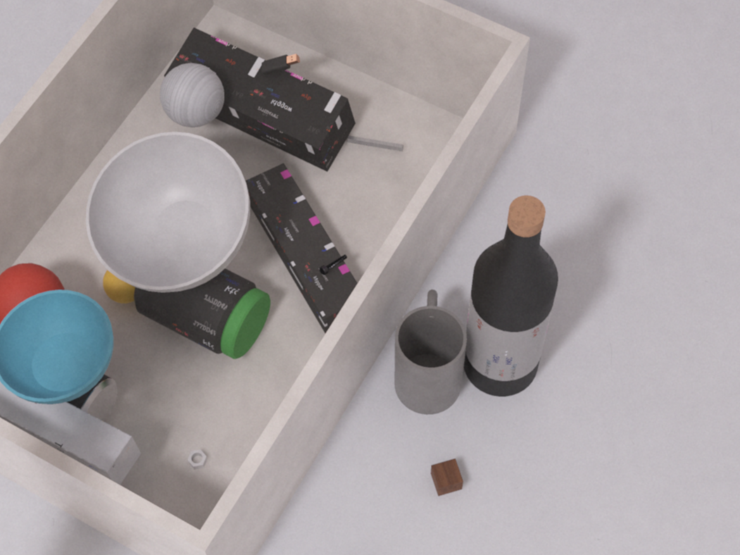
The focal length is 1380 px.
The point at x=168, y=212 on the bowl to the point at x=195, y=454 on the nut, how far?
Roughly 24.1 cm
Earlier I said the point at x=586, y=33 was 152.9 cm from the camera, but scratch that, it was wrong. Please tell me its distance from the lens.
Roughly 158.5 cm
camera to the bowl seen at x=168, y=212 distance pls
Roughly 136.9 cm
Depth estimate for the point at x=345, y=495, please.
Roughly 133 cm
